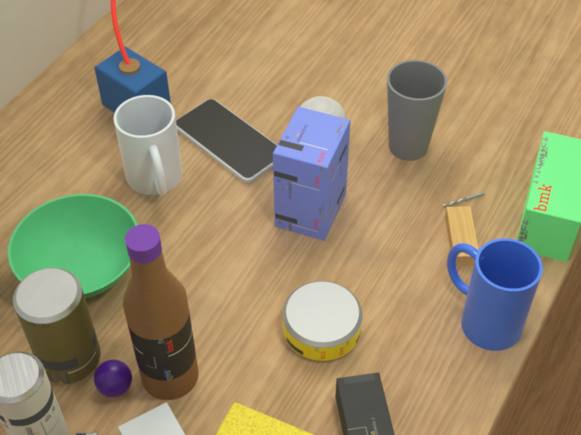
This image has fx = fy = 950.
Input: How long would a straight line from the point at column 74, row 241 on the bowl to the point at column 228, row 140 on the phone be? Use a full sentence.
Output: A straight line from the point at column 74, row 241 on the bowl to the point at column 228, row 140 on the phone would be 235 millimetres long.
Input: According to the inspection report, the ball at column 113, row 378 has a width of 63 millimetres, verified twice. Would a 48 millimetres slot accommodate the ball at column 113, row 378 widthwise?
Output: nope
